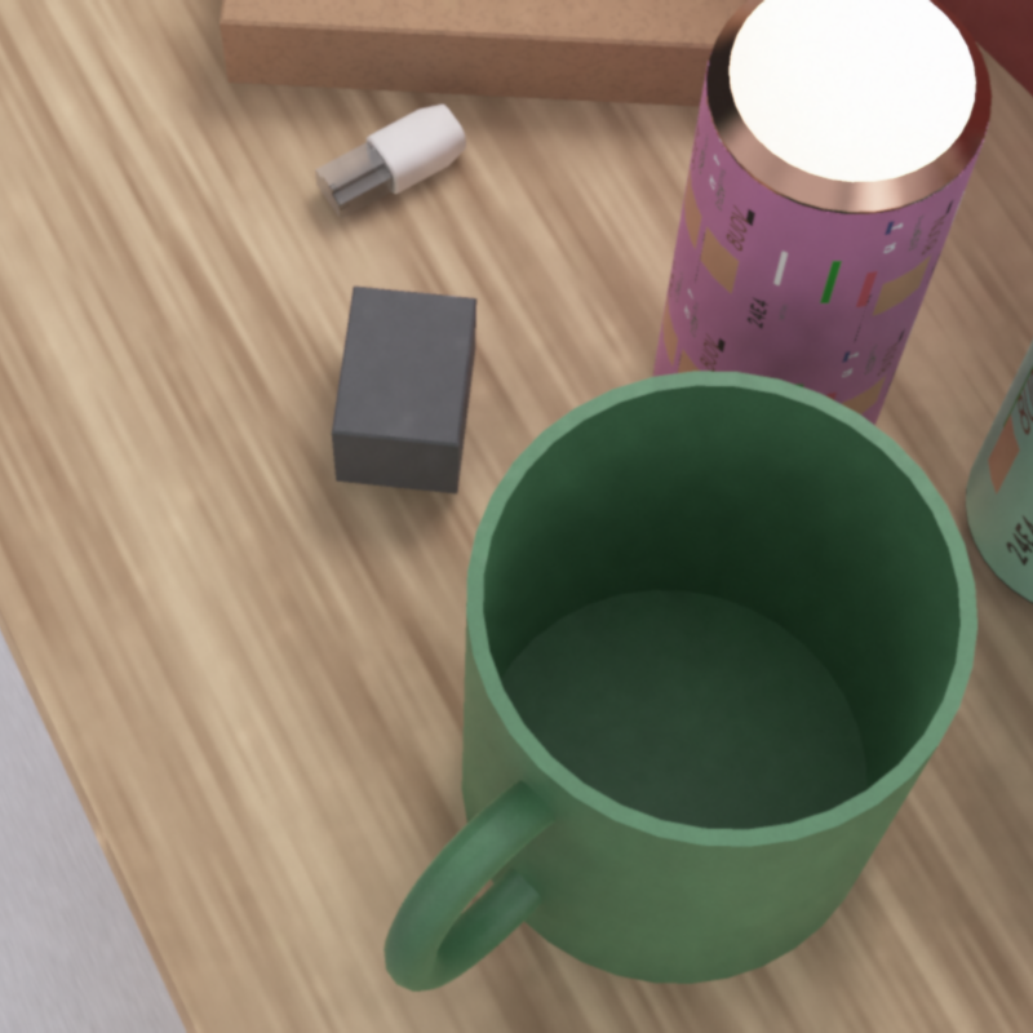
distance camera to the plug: 584 mm
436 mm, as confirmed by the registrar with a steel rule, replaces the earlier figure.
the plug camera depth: 436 mm
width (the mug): 62 mm
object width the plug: 11 mm
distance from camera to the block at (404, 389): 406 mm
